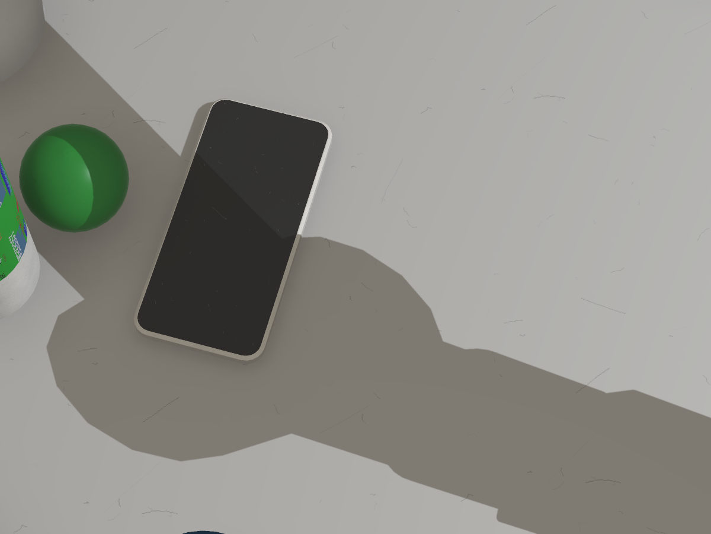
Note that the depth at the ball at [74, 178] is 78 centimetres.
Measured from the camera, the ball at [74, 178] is 78 centimetres away.
